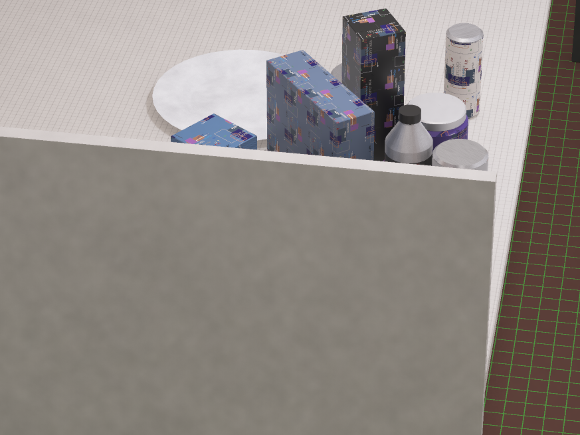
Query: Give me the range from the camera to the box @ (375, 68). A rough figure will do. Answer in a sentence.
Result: Relative to the camera, the box @ (375, 68) sits at a depth of 3.2 m.
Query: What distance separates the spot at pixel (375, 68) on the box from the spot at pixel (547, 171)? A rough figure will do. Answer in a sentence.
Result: Between the spot at pixel (375, 68) on the box and the spot at pixel (547, 171), the distance is 1.3 m.
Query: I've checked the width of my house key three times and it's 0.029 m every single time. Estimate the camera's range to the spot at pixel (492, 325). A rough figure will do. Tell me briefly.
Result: The depth of the spot at pixel (492, 325) is 2.9 m.
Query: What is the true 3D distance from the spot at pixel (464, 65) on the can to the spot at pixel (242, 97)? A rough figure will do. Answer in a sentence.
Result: As the crow flies, the spot at pixel (464, 65) on the can to the spot at pixel (242, 97) is 0.3 m.
